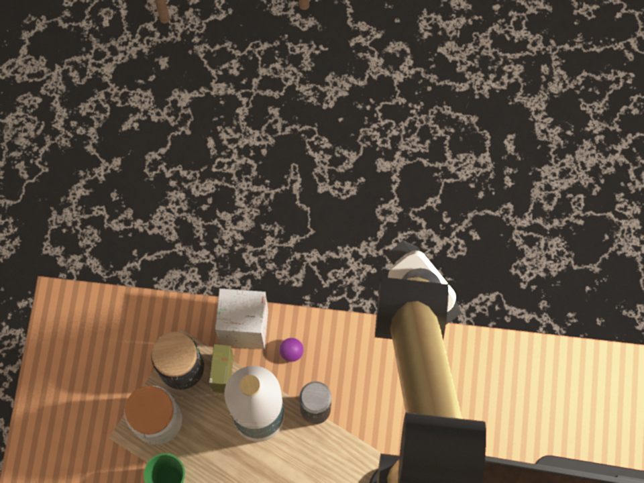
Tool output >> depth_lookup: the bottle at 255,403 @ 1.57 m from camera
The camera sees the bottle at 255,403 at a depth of 1.57 m.
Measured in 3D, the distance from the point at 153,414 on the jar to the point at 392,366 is 0.36 m.
